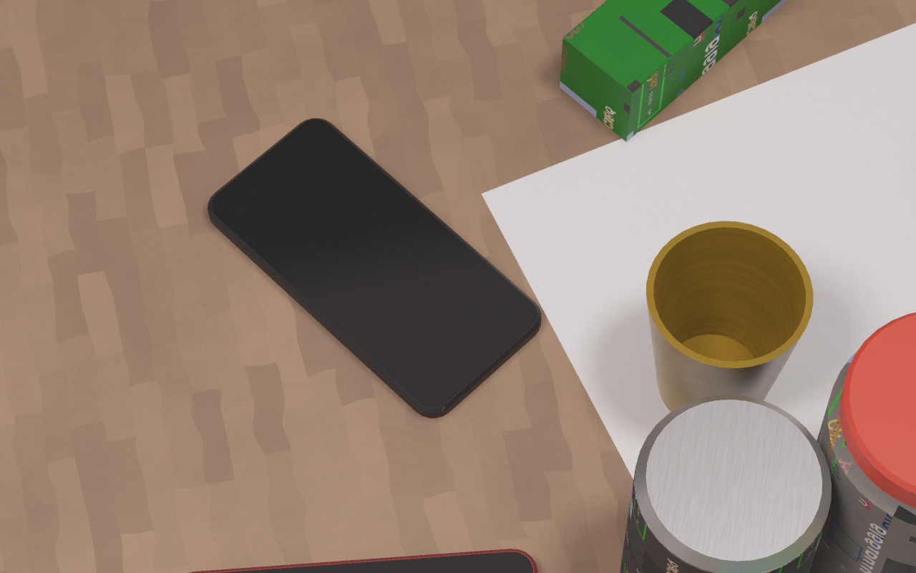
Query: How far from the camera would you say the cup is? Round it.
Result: About 105 cm
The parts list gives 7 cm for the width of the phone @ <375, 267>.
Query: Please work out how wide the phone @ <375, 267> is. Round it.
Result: 7 cm
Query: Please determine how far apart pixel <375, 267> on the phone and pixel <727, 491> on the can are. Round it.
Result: About 22 cm
